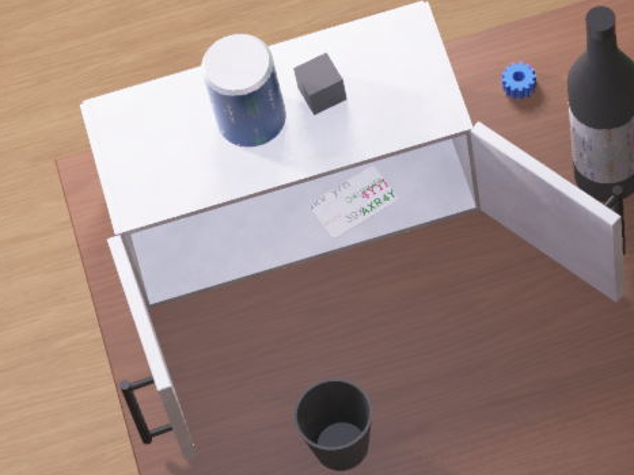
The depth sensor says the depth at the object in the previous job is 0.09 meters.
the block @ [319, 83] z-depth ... 2.84 meters
